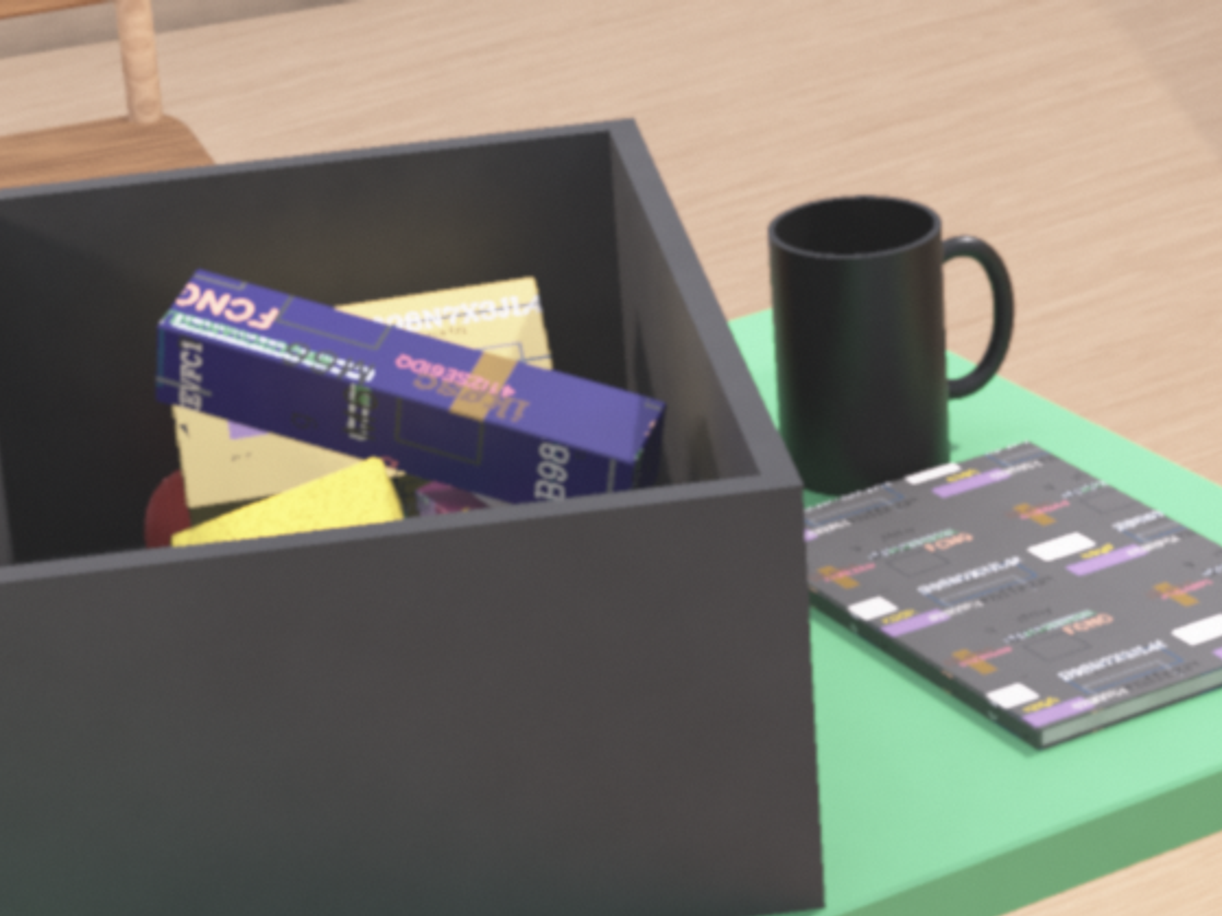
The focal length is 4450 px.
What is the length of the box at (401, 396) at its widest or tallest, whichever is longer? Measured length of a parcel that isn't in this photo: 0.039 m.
Roughly 0.2 m
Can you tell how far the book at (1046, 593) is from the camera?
Roughly 1.83 m
